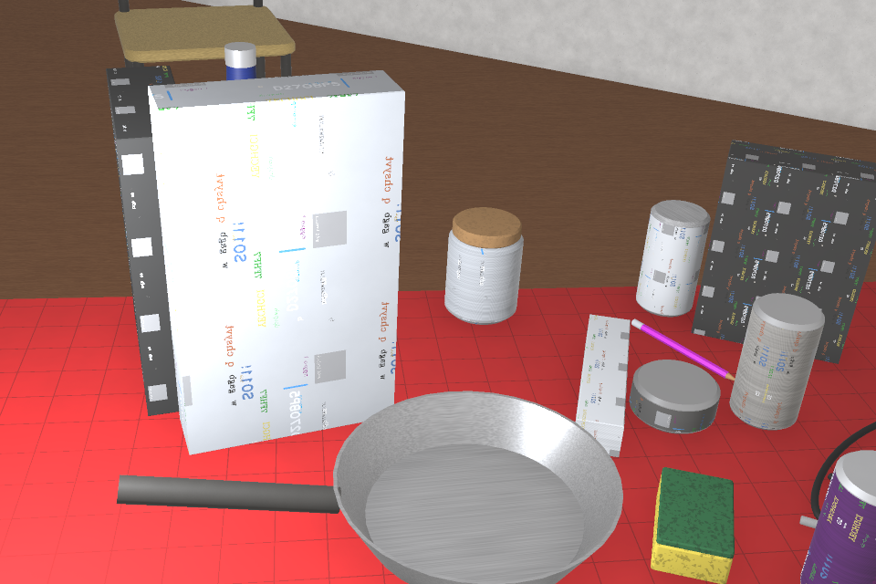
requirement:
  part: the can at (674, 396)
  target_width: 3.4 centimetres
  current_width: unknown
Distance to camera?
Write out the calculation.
Actual size: about 8.2 cm
Opposite edges: (632, 388), (717, 405)
Apparent size = sqrt((717 - 632)^2 + (405 - 388)^2) = 87 px
Focal length: about 1000 px
Depth = focal length * actual size / apparent size = 1000 * 8.2 / 87 = 94.3 cm
